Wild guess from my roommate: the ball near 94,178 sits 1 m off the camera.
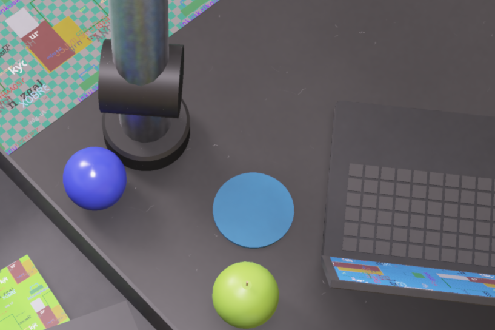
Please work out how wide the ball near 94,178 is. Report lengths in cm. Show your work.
Distance from the camera ≈ 130.6 cm
Edges: (63, 178), (126, 178)
Span in pixels = 126 − 63 = 63 px
Focal length ≈ 1140 px
Real span = distance from the camera × span in pixels / focal length = 130.6 × 63 / 1140 = 7.2 cm
